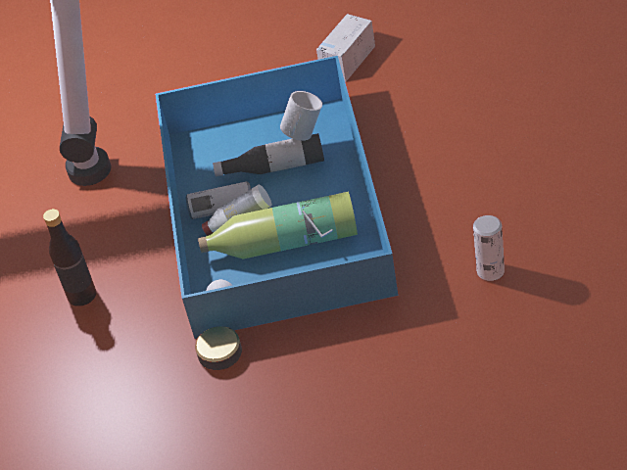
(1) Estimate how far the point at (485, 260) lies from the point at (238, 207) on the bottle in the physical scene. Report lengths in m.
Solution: 0.52 m
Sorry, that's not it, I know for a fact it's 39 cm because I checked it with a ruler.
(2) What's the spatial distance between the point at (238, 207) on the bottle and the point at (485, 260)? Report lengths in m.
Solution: The answer is 0.39 m.
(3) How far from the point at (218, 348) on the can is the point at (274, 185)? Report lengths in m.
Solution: I get 0.35 m.
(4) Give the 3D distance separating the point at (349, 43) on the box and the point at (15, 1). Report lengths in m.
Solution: I get 0.71 m.
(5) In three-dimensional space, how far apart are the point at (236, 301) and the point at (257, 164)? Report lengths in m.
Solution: 0.31 m
